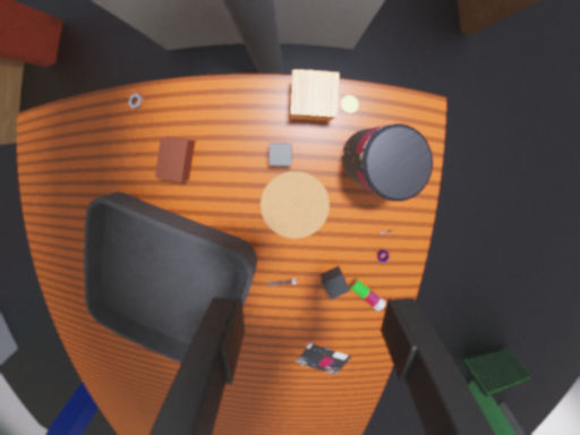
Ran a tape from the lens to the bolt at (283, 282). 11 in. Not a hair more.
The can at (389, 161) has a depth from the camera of 6.6 in.
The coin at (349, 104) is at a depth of 9.2 in.
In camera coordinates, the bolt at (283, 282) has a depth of 11 in.
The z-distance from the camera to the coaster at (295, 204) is 10.2 in.
